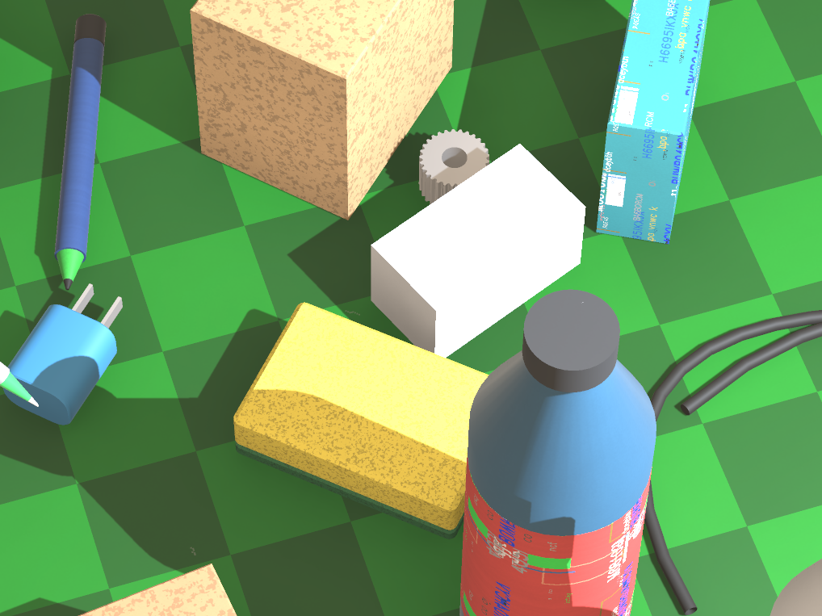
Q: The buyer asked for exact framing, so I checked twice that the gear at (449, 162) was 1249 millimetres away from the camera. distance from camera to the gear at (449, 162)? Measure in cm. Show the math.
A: Distance from the camera = 124.9 cm (from the question)
So the depth is 124.9 cm.
